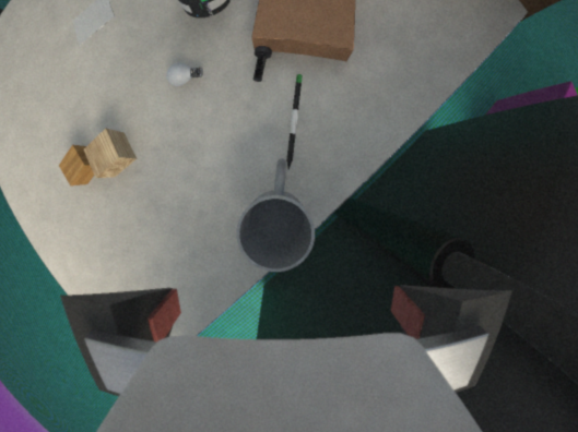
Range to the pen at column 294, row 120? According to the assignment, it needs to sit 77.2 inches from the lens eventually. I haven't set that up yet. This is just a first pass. 12.2 inches
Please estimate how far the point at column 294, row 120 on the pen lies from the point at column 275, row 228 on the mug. 5.4 inches
